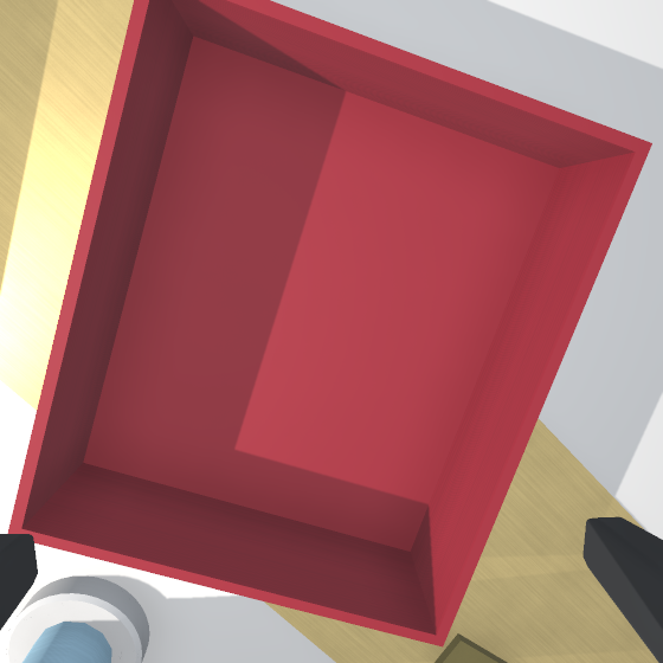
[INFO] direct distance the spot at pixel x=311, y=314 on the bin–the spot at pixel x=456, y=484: 5.5 in.
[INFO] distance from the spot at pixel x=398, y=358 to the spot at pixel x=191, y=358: 5.2 in.
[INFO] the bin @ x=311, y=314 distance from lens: 13.4 in.
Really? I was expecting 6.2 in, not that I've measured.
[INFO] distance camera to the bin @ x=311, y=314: 13.4 in.
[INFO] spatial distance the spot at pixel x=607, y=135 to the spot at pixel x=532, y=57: 3.9 in.
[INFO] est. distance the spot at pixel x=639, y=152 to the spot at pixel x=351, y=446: 9.2 in.
